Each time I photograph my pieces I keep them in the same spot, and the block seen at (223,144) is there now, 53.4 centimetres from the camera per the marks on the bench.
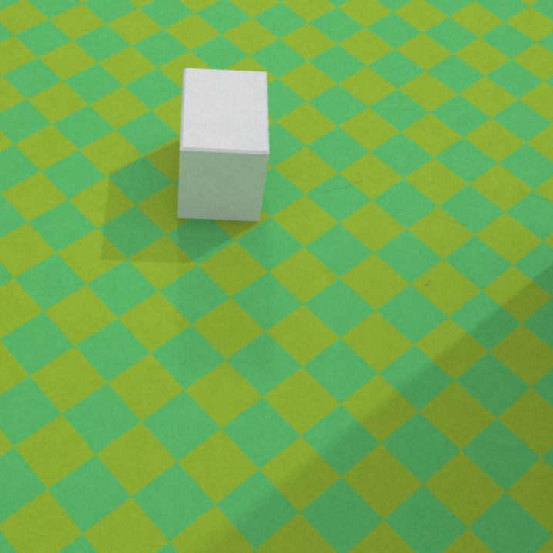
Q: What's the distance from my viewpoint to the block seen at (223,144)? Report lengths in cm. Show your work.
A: Depth = 53.4 cm (your figure)
No estimate is needed, so the answer is 53.4 cm.
